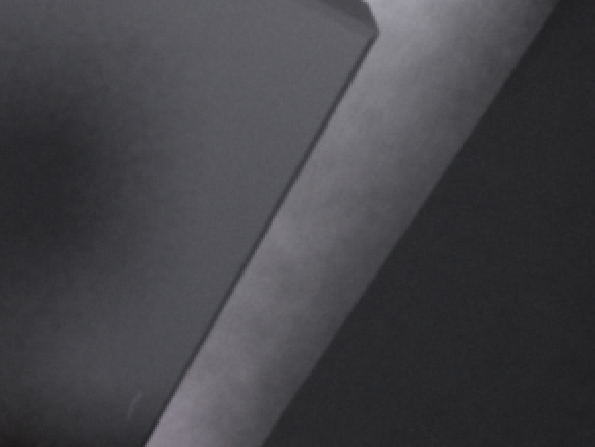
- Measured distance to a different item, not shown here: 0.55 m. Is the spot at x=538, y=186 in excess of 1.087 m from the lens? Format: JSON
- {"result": false}
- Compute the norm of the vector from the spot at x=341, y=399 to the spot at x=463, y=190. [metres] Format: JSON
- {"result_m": 0.3}
